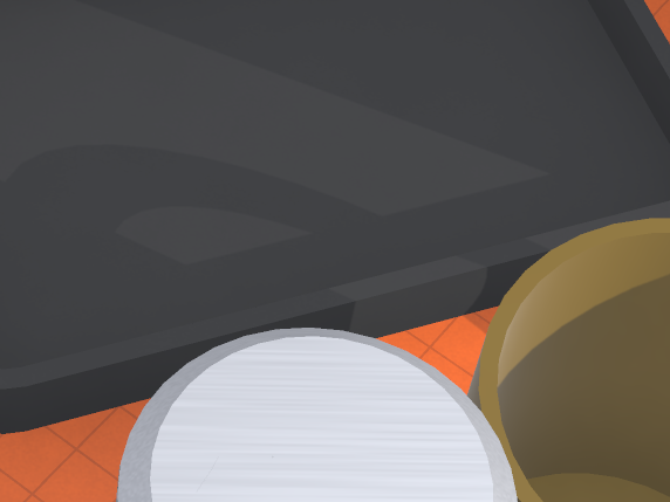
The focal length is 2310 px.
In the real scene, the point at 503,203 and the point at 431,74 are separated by 3.7 centimetres, point to point.
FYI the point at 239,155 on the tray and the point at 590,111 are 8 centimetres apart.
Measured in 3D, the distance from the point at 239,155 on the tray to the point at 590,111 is 8 centimetres.
